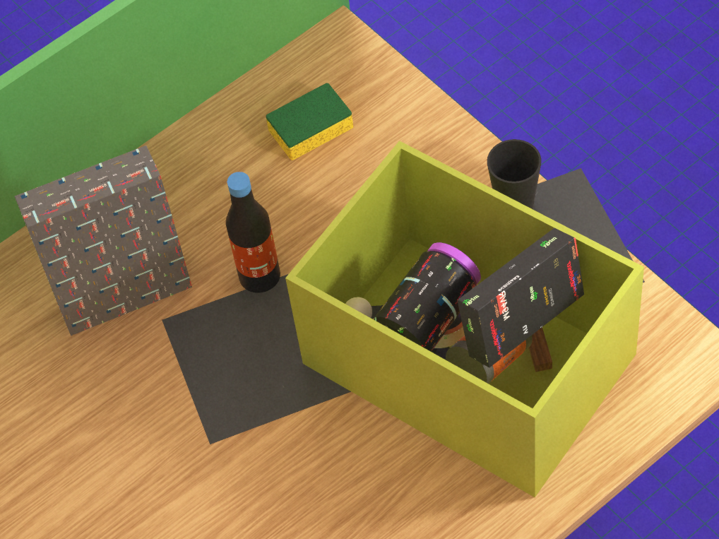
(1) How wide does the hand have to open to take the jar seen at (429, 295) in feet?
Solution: 0.3
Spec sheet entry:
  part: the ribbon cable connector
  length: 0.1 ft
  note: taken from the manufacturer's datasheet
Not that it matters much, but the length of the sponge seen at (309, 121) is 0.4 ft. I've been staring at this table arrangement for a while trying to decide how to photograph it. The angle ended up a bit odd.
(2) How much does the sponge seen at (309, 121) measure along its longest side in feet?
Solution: 0.4
